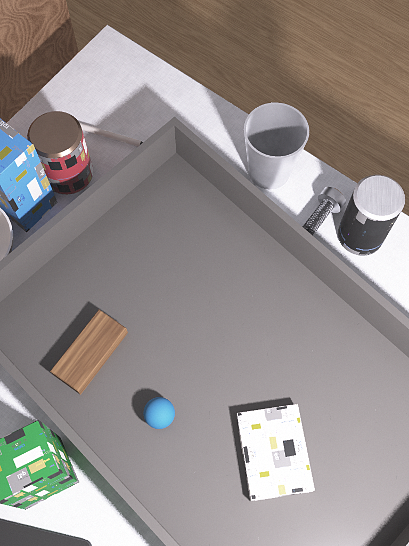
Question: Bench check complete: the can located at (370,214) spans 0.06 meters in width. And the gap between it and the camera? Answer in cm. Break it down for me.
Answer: True size = 6.0 cm (as stated)
Edges: (348, 204), (392, 226)
Size in pixels = √((392 - 348)² + (226 - 204)²) = 49 px
Focal length ≈ 700 px
Distance from the camera = focal length × true size / size in pixels = 700 × 6.0 / 49 = 85.7 cm
